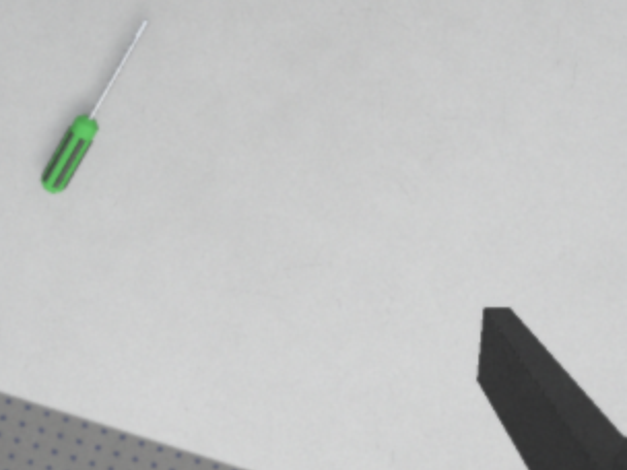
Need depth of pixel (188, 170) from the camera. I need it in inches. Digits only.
17.4
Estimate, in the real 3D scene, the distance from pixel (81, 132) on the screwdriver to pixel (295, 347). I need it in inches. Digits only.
6.9
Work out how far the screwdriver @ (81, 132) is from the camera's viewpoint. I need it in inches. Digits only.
16.3
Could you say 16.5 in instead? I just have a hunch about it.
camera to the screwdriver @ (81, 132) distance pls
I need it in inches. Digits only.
16.3
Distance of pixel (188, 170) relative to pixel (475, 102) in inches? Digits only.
6.2
